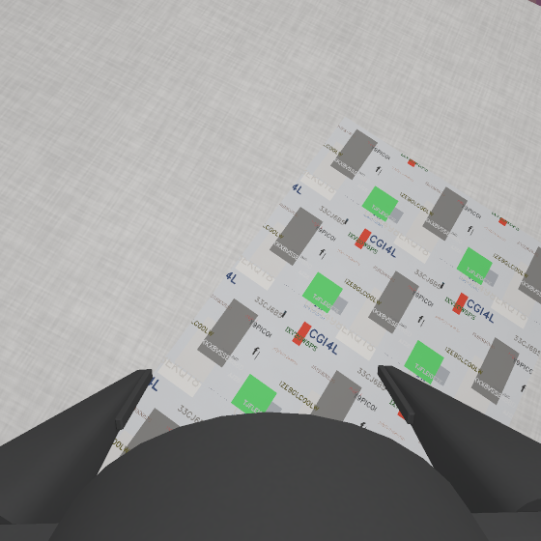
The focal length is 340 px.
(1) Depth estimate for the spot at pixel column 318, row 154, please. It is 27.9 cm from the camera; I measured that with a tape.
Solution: 27.9 cm
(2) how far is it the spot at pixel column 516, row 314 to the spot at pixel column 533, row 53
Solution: approx. 25.9 cm
